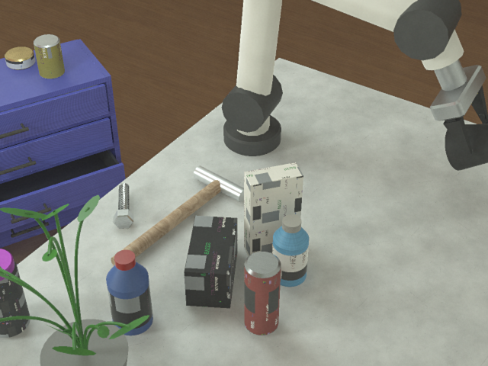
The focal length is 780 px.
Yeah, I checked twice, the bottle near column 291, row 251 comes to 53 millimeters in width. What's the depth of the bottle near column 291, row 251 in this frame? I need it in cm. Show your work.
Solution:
Physical size = 5.3 cm (your figure)
Edges: (272, 250), (307, 250)
Size in the image = 307 - 272 = 35 px
Distance from the camera = focal length * physical size / size in the image = 780 * 5.3 / 35 = 118.1 cm
